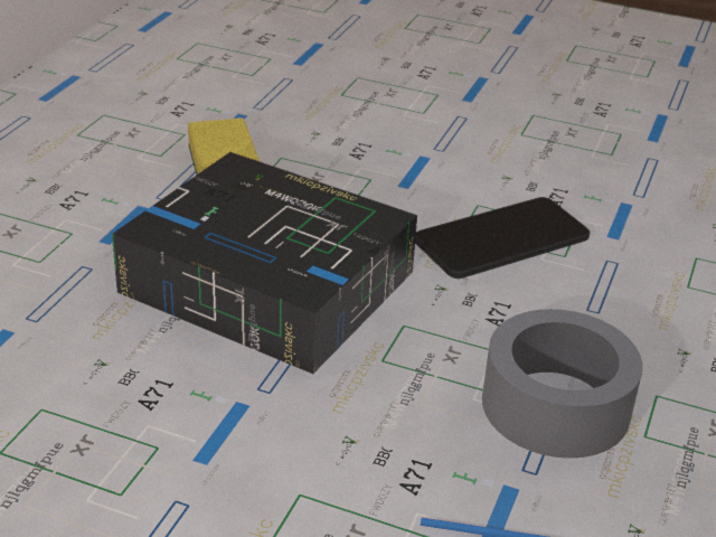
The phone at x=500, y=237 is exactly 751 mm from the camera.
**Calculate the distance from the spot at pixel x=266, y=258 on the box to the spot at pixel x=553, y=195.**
Approx. 249 mm.

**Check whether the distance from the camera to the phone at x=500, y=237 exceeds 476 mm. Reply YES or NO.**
YES.

